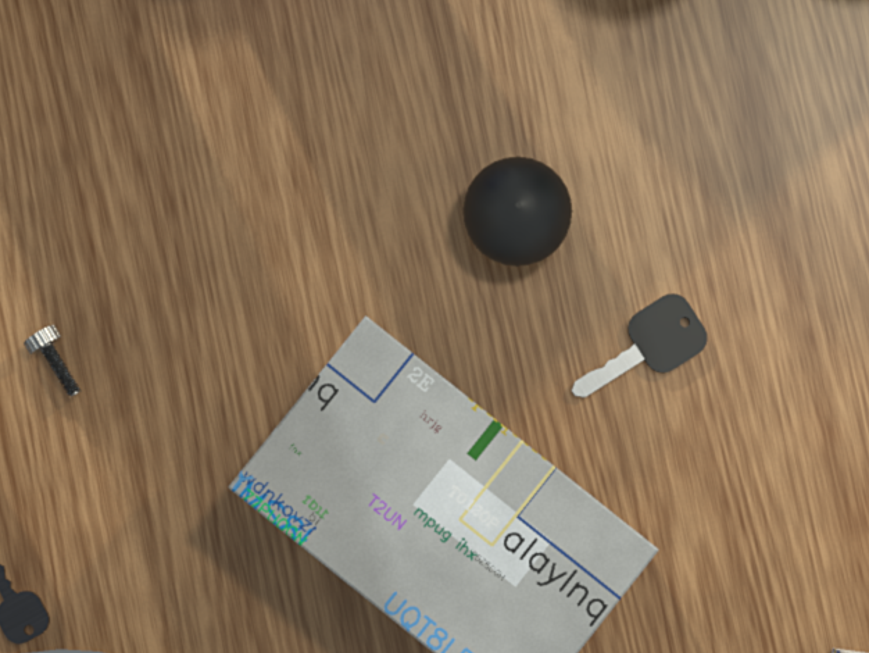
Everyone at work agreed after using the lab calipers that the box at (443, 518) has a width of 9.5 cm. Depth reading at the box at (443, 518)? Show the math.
Actual size ~ 9.5 cm (from the question)
Endpoints: (375, 604), (511, 434)
Apparent size = sqrt((511 - 375)**2 + (604 - 434)**2) = 218 px
Focal length ~ 2680 px
Depth = focal length * actual size / apparent size = 2680 * 9.5 / 218 = 116.8 cm
